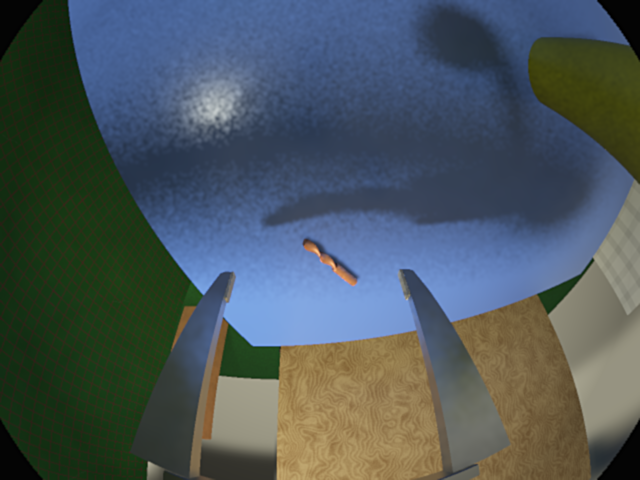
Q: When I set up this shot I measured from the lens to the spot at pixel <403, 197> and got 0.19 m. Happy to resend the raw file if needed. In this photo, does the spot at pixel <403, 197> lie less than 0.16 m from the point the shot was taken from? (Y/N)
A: N
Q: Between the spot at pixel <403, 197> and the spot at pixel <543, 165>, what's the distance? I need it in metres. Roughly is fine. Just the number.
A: 0.18
